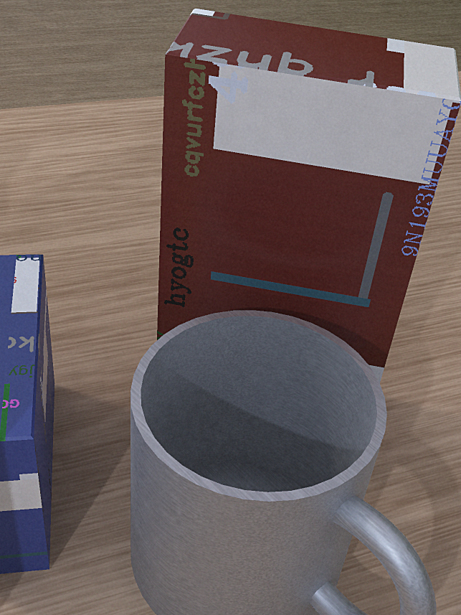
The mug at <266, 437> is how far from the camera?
0.305 meters
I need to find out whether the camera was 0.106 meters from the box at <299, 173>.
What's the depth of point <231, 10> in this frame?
2.656 meters
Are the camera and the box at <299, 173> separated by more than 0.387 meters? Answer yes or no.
No
